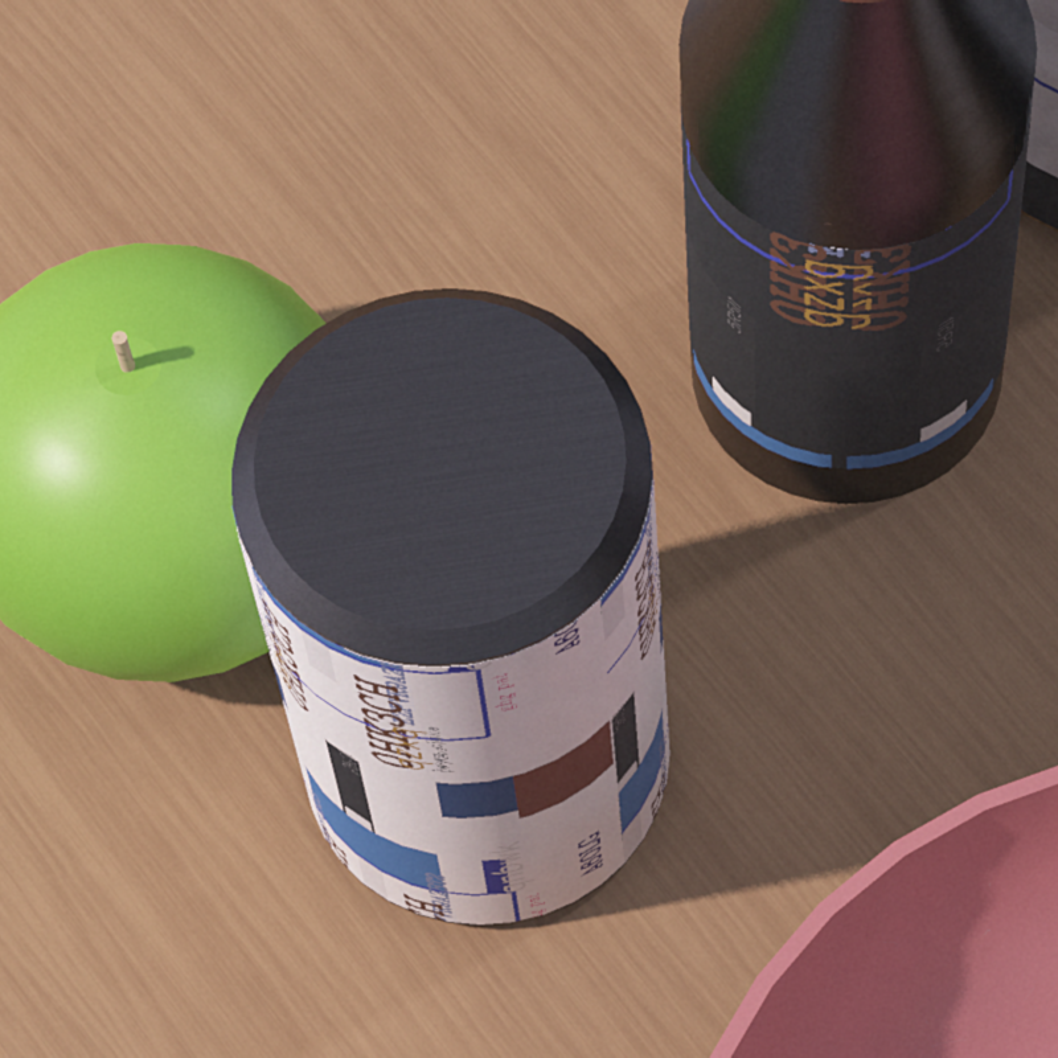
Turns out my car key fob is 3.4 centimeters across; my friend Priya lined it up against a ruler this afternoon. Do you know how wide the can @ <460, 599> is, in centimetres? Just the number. 6.4
